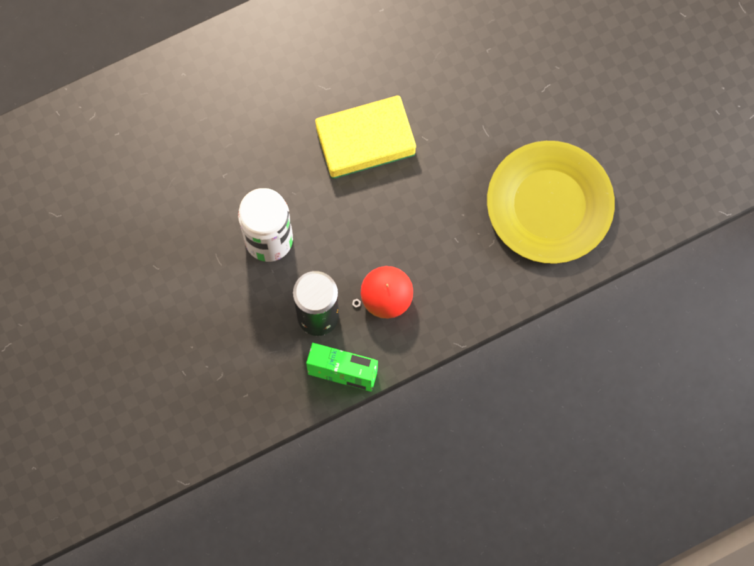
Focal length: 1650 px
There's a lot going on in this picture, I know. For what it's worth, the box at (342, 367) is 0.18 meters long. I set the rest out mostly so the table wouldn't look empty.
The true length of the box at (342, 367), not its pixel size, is 0.18 meters.
